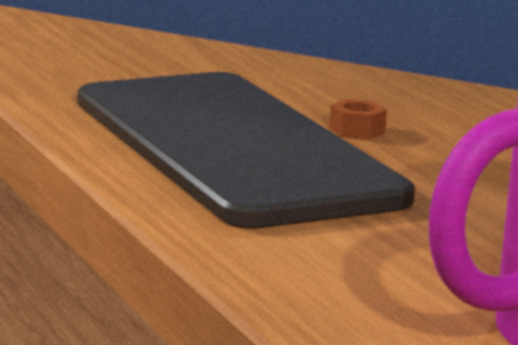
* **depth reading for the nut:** 67.3 cm
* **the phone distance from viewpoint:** 63.3 cm
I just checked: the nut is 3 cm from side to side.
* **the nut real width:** 3 cm
